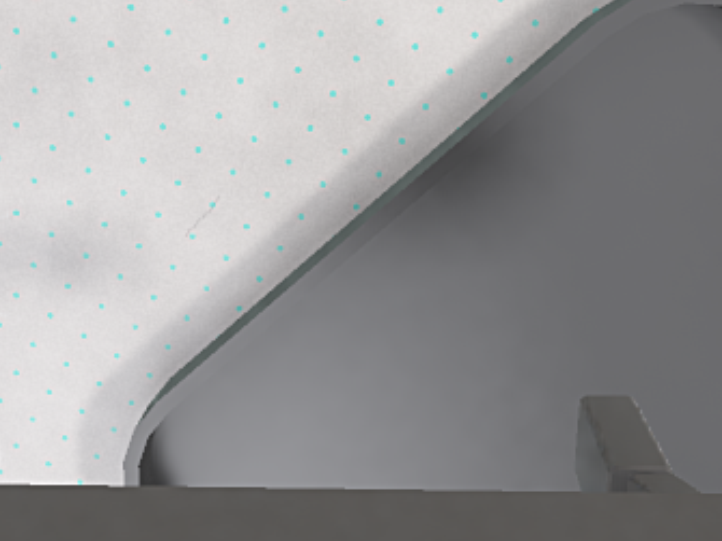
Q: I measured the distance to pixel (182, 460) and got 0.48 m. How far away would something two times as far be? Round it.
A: 0.96 m
